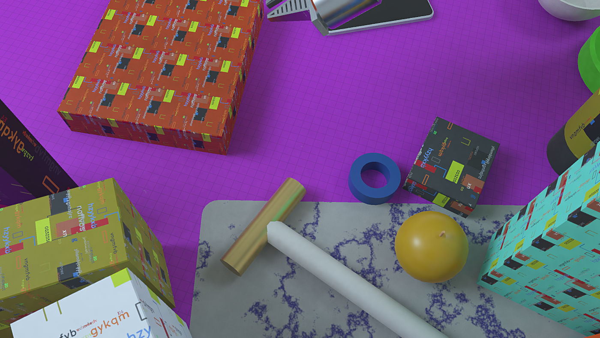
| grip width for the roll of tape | 5cm |
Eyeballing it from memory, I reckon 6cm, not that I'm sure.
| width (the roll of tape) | 5cm |
